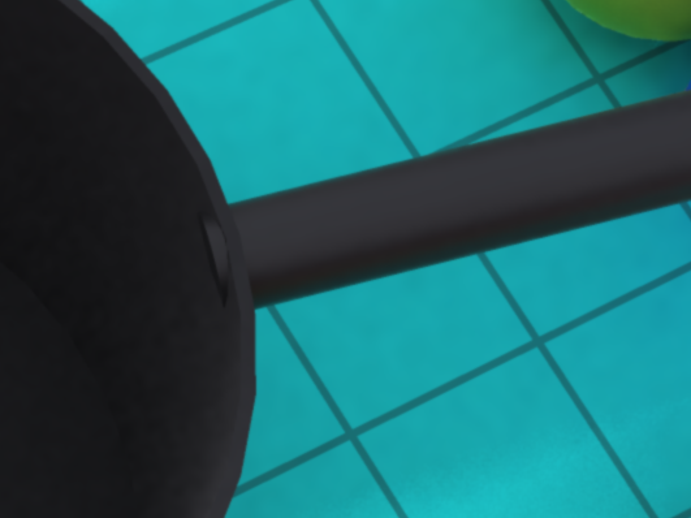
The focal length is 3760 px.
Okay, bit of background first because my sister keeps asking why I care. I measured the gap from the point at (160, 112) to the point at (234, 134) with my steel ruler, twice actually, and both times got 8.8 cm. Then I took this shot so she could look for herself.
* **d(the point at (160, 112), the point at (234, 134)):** 8.8 cm
